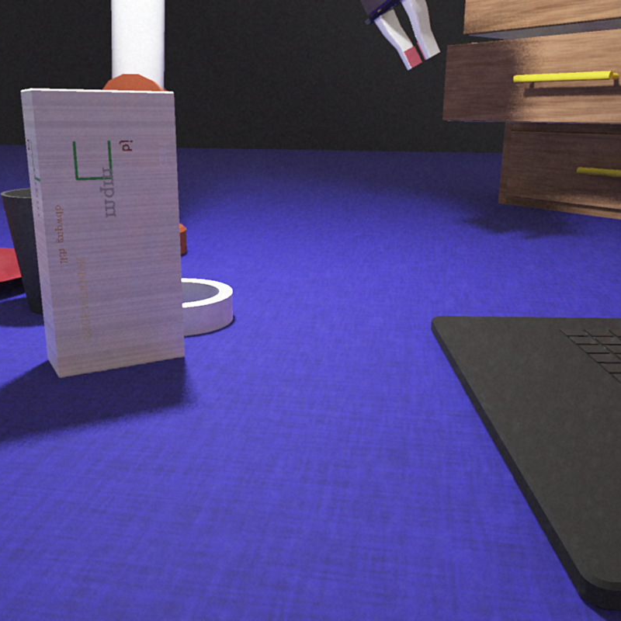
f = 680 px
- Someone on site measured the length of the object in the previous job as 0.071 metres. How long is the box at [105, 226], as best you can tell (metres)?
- 0.184 metres
